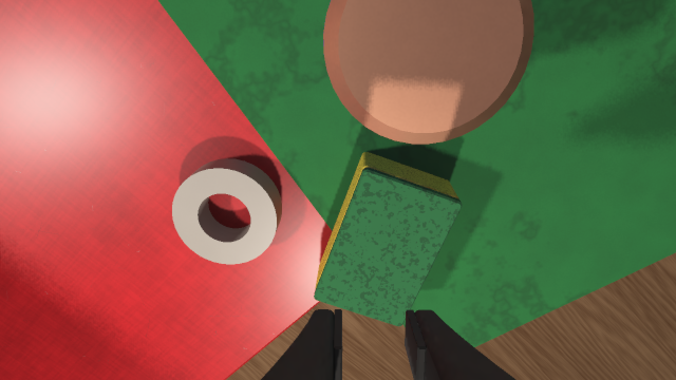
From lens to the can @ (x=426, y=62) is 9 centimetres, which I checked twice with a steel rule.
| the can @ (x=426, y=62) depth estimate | 9 centimetres |
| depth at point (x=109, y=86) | 21 centimetres |
